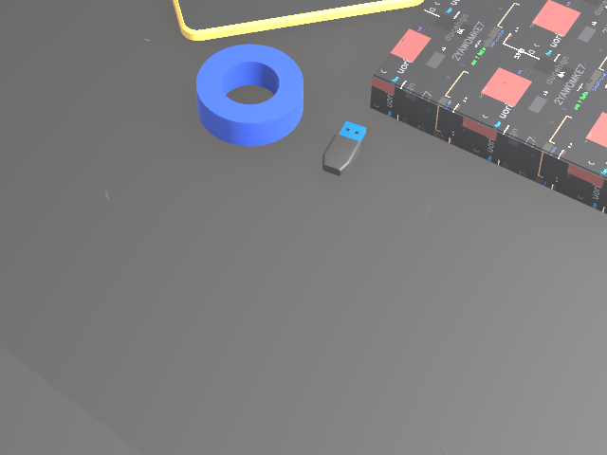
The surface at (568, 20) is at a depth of 0.951 m.
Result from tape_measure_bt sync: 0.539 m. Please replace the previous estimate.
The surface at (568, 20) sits 0.539 m from the camera.
